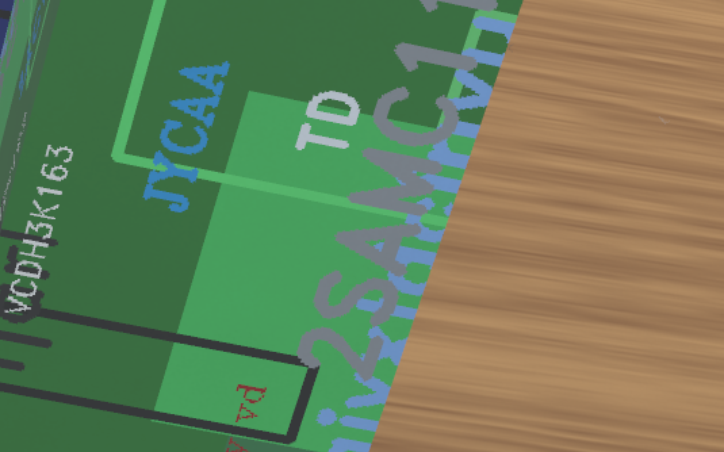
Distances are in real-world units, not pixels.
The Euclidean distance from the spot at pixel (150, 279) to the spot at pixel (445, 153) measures 5.4 cm.
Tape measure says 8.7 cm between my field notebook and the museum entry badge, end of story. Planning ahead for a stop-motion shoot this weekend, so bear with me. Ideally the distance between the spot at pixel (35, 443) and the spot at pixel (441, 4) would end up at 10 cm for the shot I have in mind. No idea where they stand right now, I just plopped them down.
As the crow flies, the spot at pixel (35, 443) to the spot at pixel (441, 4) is 10.9 cm.
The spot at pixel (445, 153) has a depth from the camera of 59.4 cm.
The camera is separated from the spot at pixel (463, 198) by 88.9 cm.
